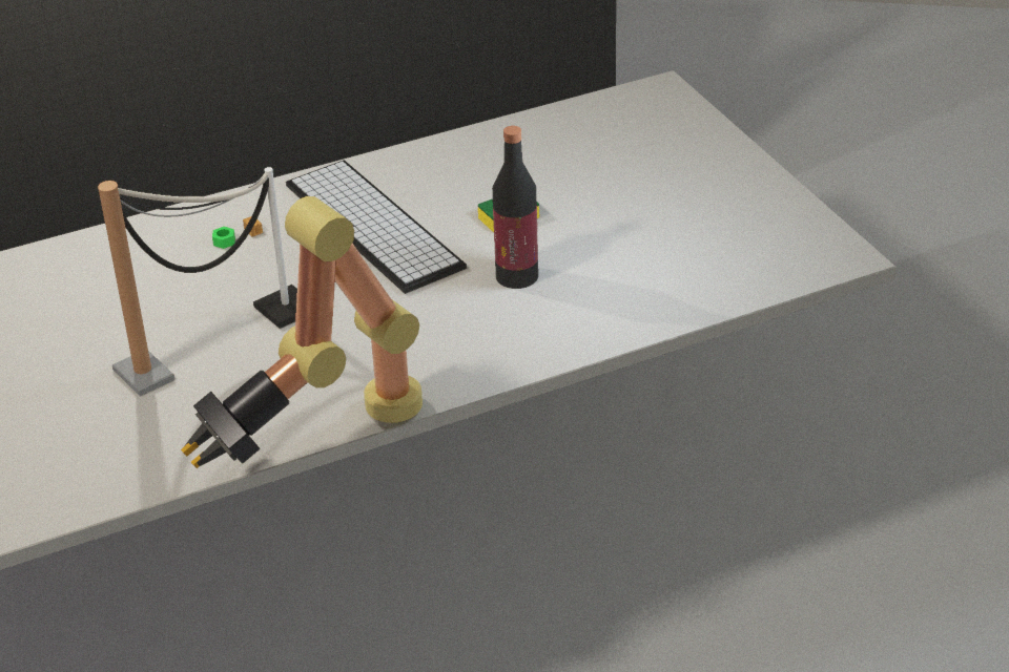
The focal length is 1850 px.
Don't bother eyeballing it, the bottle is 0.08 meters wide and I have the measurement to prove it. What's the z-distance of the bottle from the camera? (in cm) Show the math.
Physical size: about 8.0 cm, as given
Edges: (493, 207), (536, 206)
Size in pixels = sqrt((536 - 493)^2 + (207 - 206)^2) = 43 px
Distance = focal length * physical size / size in pixels = 1850 * 8.0 / 43 = 344.2 cm
